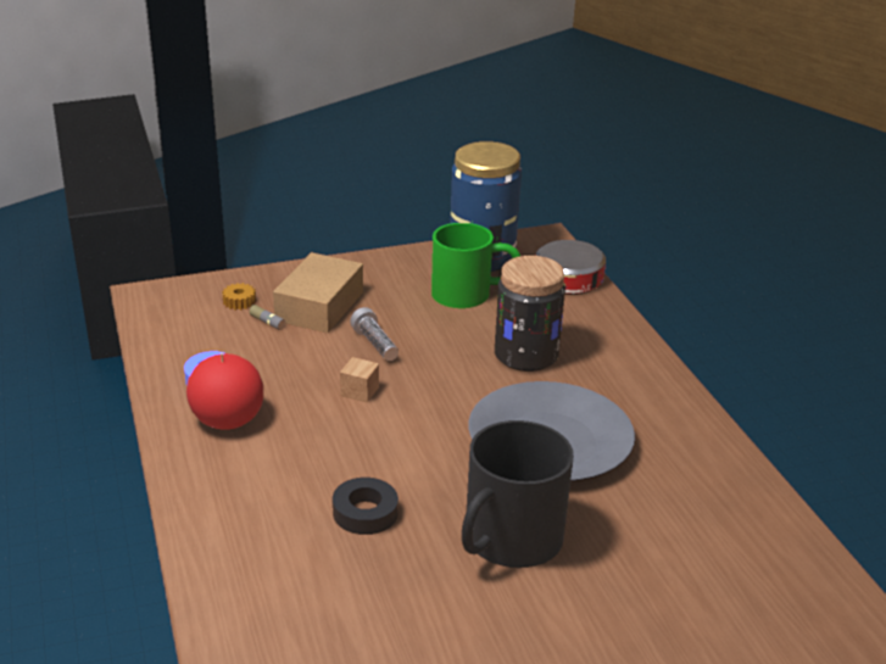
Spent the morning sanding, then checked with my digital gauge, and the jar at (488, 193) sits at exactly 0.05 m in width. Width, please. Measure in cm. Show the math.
True span = 5.0 cm, as given
No estimate is needed, so the answer is 5.0 cm.
